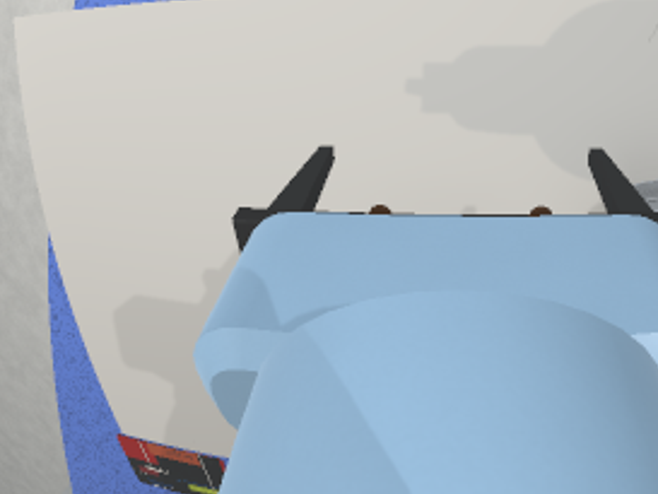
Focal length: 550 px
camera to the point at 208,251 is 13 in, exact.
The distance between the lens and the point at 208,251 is 13 in.
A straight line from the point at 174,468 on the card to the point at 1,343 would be 86.1 in long.
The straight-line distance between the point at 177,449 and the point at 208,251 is 8.1 in.
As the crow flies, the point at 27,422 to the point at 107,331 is 101.4 in.
